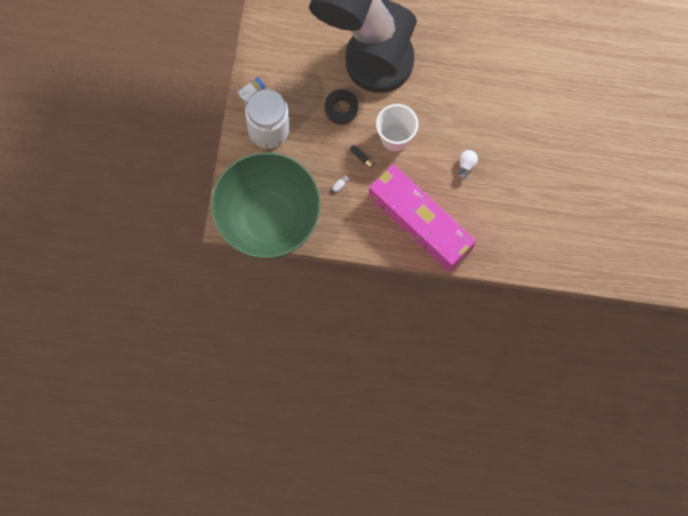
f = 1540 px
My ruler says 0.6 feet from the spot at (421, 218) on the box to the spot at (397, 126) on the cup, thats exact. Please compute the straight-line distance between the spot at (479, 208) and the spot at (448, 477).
2.2 feet

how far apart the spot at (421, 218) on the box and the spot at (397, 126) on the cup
0.6 feet

